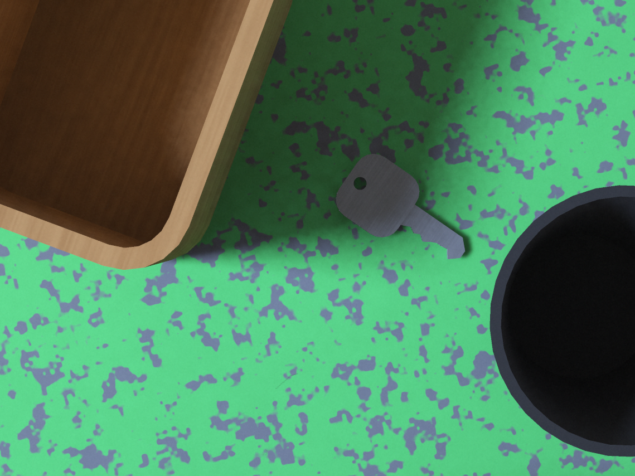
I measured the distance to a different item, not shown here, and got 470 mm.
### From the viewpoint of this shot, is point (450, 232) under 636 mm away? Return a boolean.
true

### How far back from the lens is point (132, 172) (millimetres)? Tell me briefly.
Looks like 515 mm.

